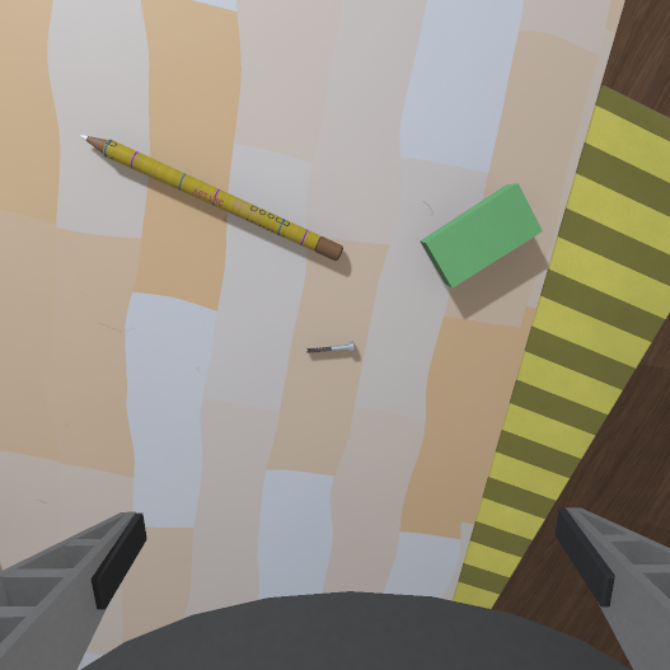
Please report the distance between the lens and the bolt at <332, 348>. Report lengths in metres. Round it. 0.23
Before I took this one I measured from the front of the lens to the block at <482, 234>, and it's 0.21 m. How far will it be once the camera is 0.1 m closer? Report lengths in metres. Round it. 0.11
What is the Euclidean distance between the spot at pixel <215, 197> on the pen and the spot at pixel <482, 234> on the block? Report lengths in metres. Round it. 0.12
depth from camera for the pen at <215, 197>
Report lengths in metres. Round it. 0.21
